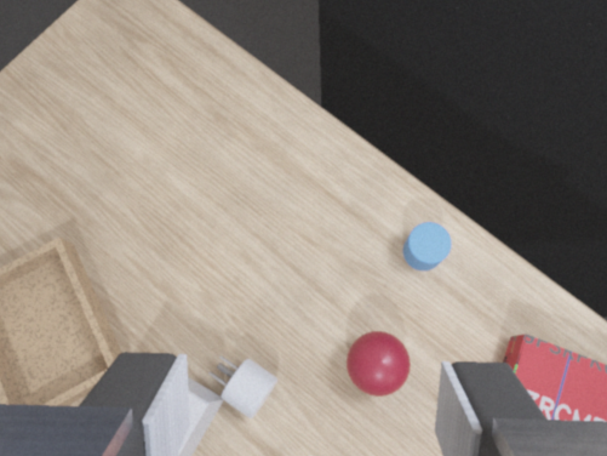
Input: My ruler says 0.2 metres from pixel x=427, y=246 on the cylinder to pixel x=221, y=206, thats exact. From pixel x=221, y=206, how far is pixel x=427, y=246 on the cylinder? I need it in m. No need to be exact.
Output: 0.2 metres
